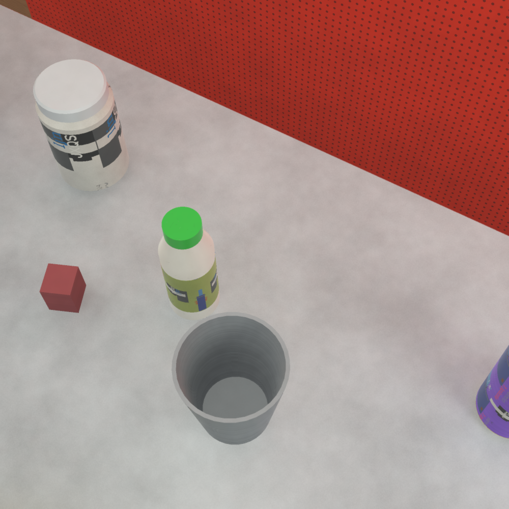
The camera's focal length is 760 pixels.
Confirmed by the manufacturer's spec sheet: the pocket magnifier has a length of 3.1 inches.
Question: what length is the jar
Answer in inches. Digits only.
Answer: 4.9

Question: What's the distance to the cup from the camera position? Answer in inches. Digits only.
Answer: 24.3

